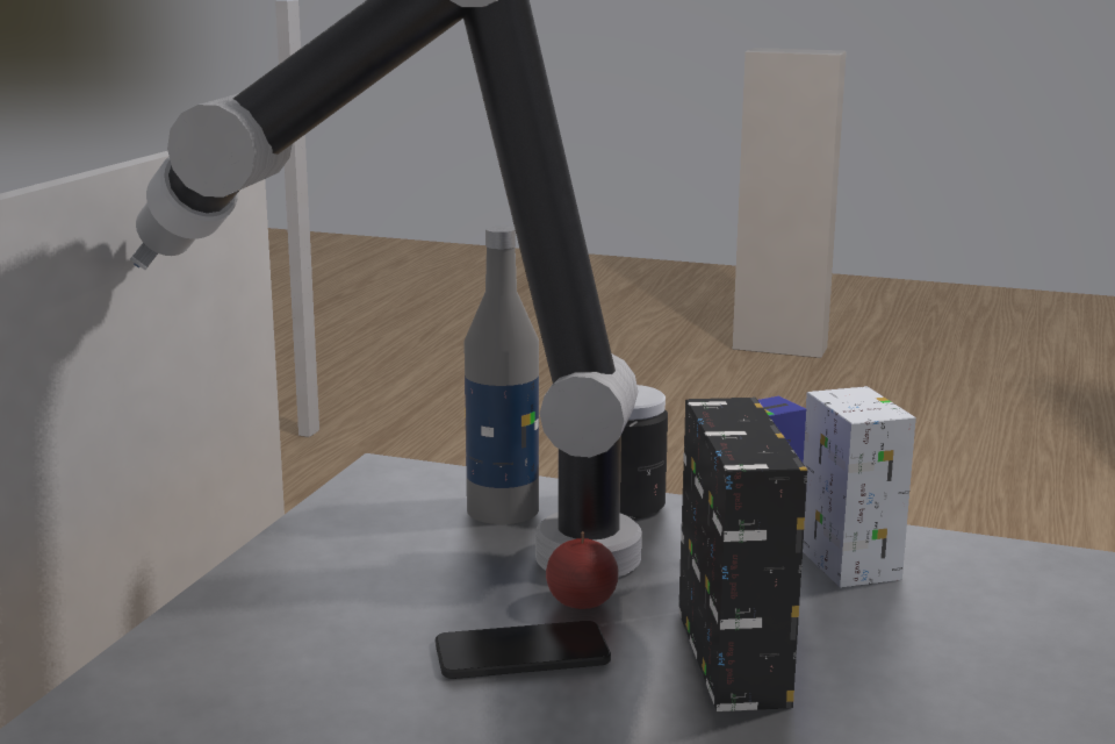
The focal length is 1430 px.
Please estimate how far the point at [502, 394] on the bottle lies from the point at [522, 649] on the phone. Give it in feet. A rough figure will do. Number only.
1
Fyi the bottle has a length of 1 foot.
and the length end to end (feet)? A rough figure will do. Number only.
1
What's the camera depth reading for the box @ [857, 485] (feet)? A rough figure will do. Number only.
4
